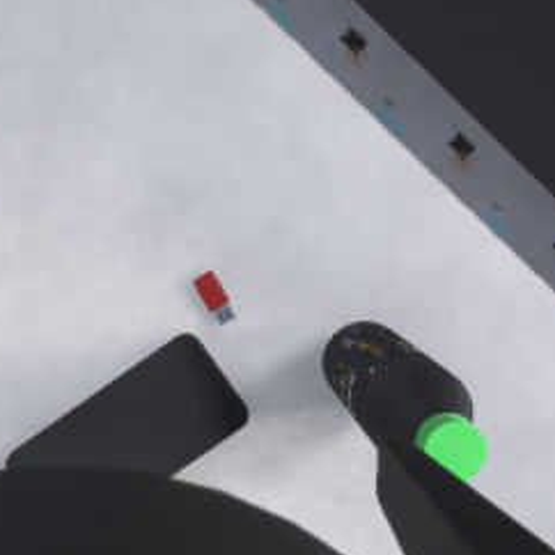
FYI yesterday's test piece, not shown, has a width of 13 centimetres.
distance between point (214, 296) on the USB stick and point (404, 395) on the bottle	16 centimetres
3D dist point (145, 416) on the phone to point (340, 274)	16 centimetres
